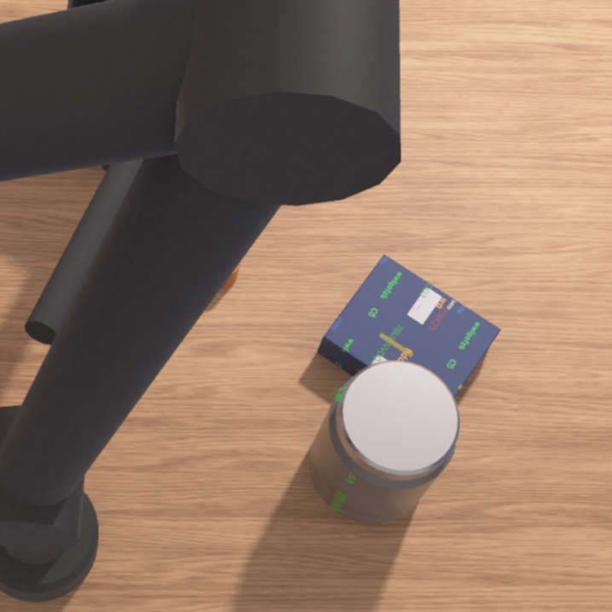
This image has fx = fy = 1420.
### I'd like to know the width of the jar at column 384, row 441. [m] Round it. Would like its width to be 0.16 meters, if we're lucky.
Edge to edge, the jar at column 384, row 441 spans 0.07 meters.

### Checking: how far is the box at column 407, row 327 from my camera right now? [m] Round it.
The camera is separated from the box at column 407, row 327 by 0.93 meters.

